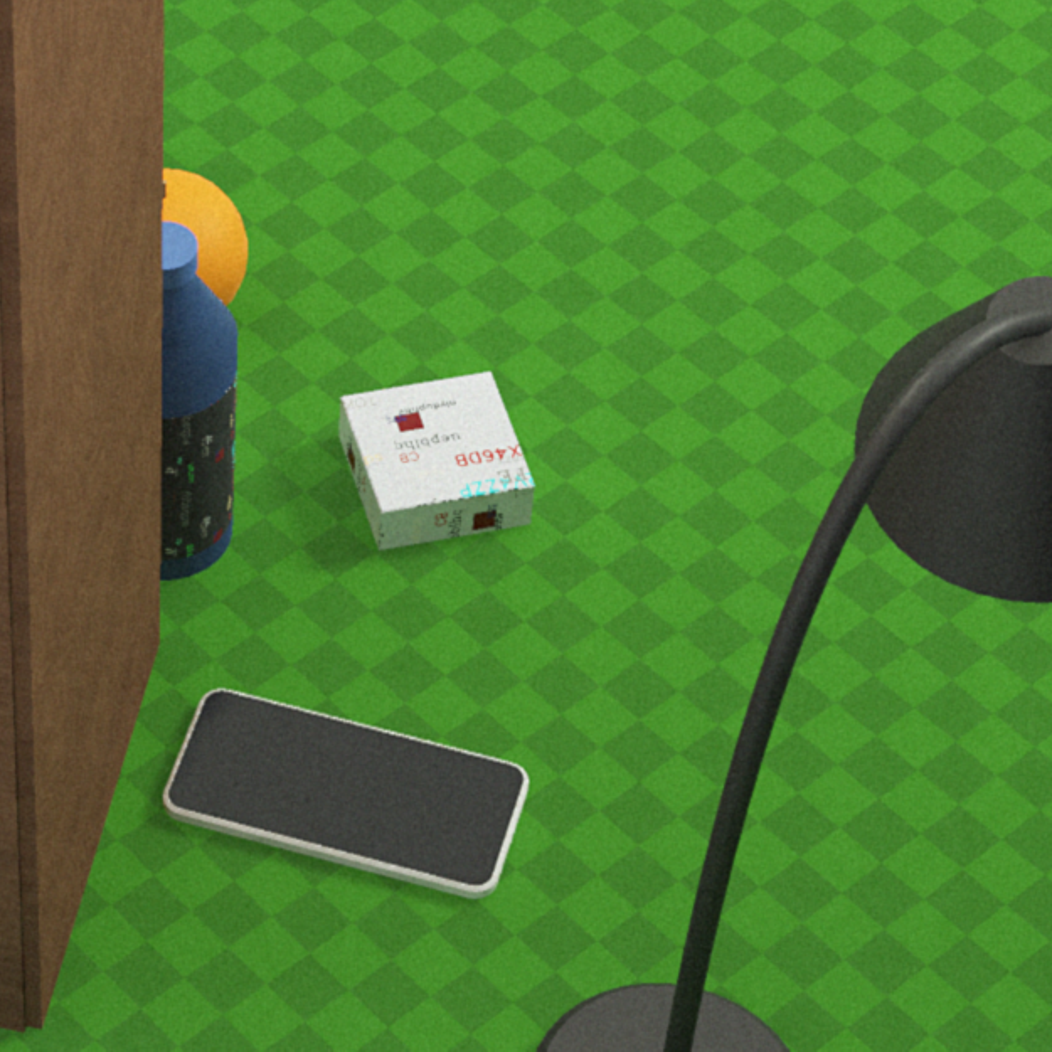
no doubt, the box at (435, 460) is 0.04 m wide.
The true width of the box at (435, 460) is 0.04 m.
